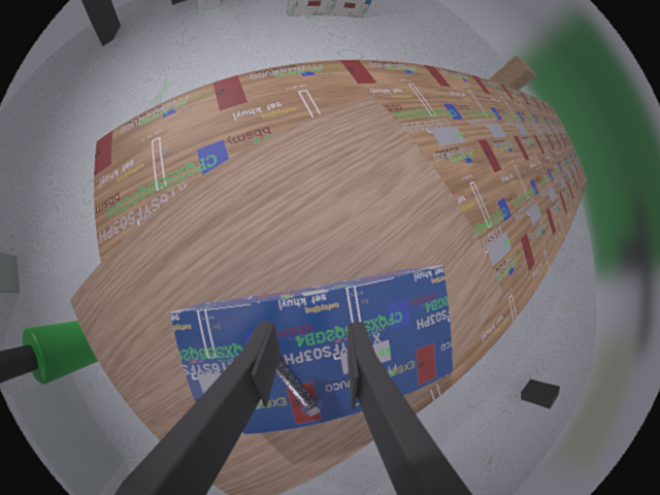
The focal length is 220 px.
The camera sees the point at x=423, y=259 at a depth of 10 inches.
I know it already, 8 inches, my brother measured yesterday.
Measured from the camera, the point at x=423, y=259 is 8 inches away.
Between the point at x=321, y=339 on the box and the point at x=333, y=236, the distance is 4 inches.
